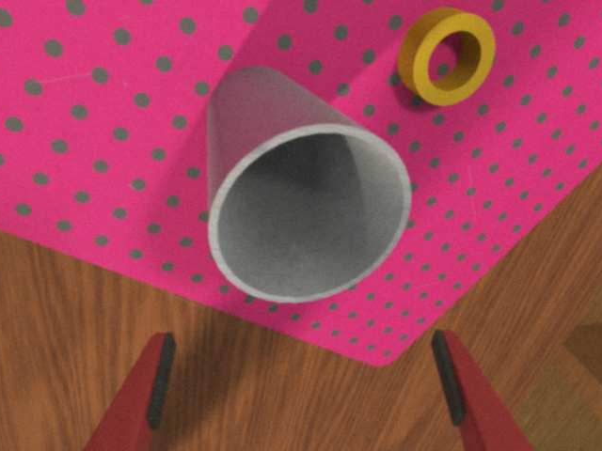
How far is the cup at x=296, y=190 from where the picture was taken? Around 9.3 inches
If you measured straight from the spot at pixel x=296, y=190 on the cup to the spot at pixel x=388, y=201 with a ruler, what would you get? Around 2.6 inches
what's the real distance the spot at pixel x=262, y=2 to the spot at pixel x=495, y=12 Around 5.3 inches
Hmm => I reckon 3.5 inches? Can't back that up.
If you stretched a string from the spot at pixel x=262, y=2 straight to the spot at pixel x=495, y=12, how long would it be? Around 5.3 inches
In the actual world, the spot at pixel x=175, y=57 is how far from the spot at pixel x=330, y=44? Around 3.2 inches
